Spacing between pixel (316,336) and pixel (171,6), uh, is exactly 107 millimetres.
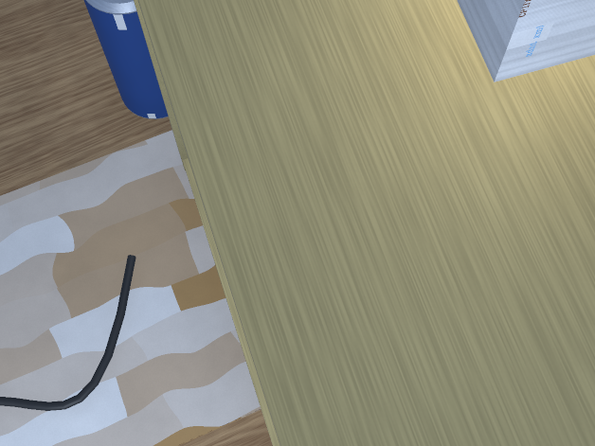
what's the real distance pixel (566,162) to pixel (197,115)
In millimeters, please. Approx. 100 millimetres
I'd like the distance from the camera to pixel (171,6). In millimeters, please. Approx. 250 millimetres
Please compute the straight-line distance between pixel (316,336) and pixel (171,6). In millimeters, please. 107 millimetres
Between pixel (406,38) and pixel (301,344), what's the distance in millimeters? Approx. 94 millimetres
